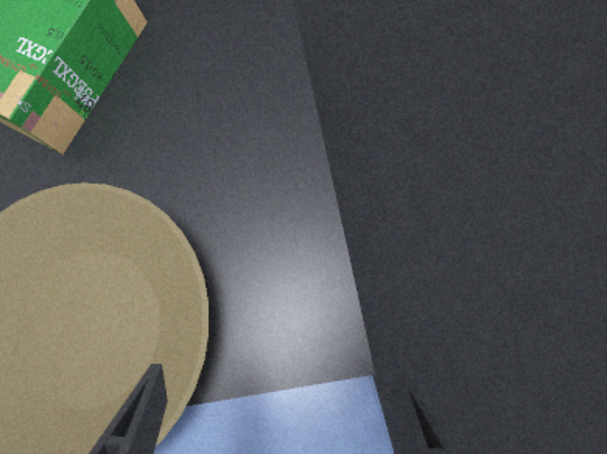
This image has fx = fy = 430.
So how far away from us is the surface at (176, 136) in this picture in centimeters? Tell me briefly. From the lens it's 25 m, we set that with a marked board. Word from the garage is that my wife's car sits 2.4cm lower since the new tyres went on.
25 m can't be right. It looks like about 24.6cm.
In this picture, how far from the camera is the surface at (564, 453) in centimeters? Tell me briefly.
Approximately 88.9cm.
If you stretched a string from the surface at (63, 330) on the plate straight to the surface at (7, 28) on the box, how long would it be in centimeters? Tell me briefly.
Approximately 16.2cm.
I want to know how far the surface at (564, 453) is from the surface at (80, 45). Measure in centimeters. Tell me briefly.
That's roughly 107.8cm.
